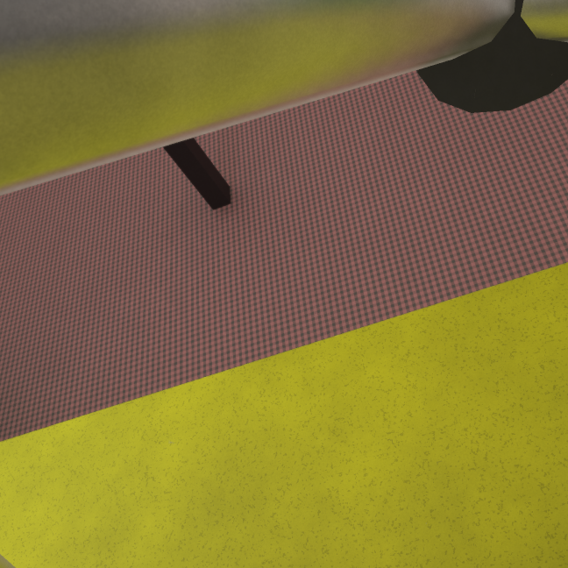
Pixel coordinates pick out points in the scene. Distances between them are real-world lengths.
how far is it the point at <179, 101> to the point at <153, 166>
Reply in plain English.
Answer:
Estimated: 183.7 centimeters.
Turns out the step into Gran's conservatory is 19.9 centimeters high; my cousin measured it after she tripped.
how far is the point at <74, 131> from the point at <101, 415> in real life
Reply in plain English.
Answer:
Estimated: 43.7 centimeters.
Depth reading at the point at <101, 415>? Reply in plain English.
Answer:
52.4 centimeters from the camera.
